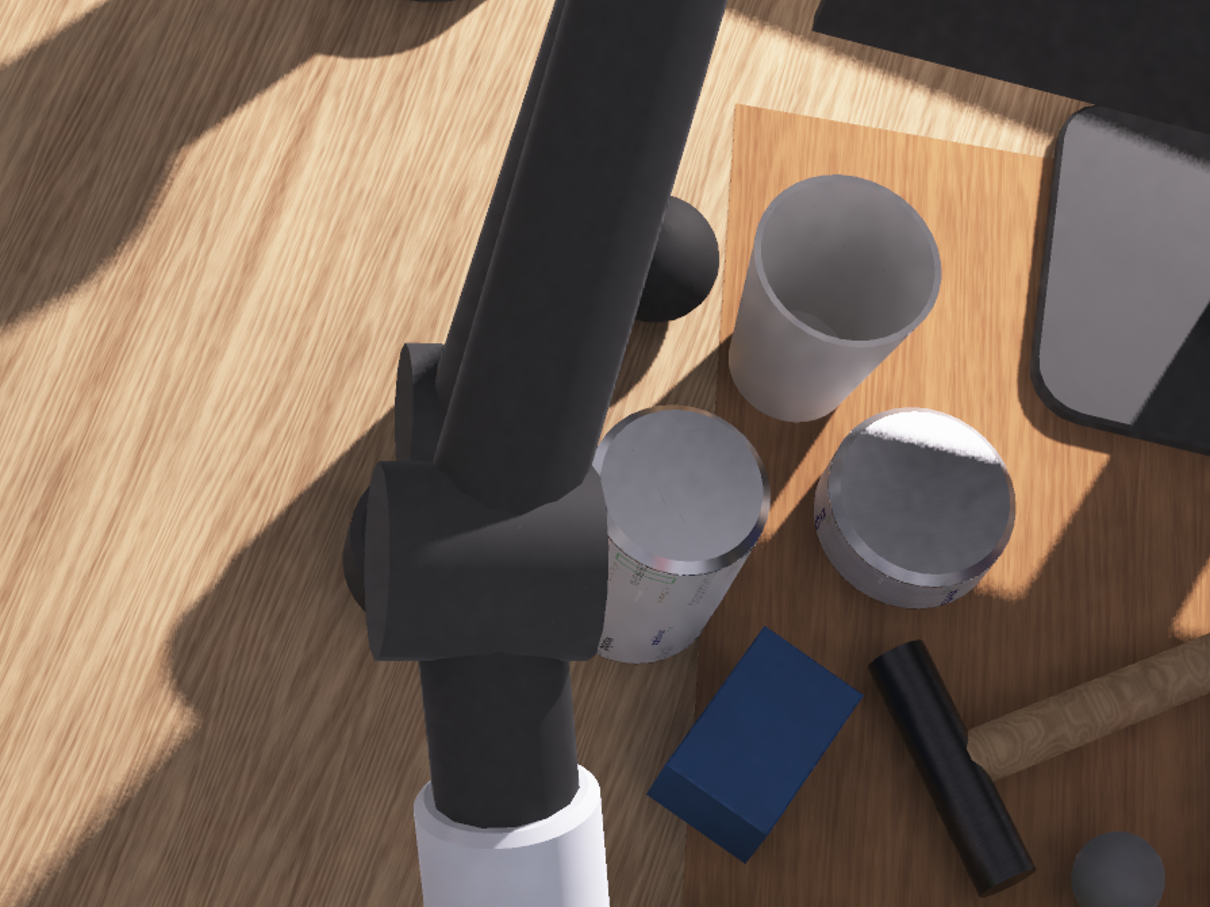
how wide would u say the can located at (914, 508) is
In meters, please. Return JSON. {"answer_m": 0.08}
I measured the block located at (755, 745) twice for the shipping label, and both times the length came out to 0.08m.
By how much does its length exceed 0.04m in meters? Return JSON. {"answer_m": 0.04}
